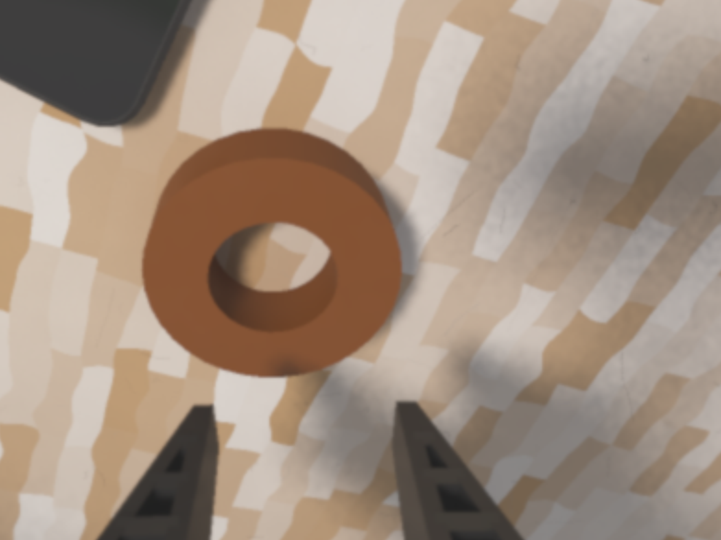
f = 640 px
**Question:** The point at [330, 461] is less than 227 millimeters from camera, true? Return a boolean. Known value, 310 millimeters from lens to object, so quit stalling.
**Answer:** false

